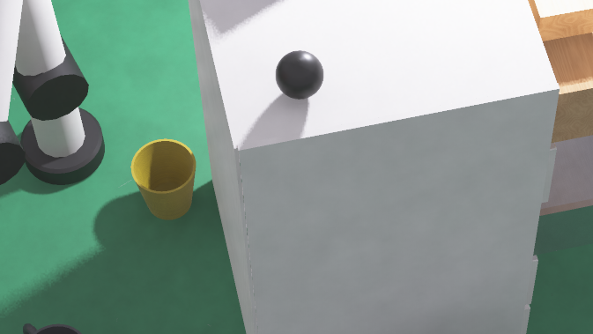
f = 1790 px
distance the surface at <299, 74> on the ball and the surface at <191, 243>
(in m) 0.64 metres.
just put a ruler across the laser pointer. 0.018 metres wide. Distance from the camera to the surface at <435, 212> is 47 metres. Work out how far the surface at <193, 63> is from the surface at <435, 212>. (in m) 0.67 metres.
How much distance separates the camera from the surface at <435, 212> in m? It looks closer to 1.8 metres, so I'd double-check that 47 metres.
